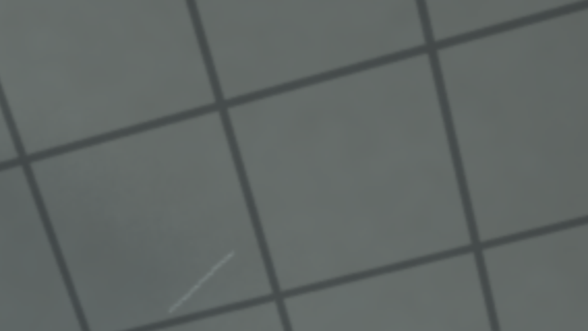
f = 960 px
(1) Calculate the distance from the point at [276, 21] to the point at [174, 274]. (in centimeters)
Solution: Around 4.2cm
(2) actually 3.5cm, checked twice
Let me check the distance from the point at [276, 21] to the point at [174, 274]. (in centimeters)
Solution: 3.5cm
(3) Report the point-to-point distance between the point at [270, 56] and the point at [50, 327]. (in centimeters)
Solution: Around 4.7cm
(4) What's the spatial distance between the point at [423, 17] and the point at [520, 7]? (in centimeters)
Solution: Around 1.1cm
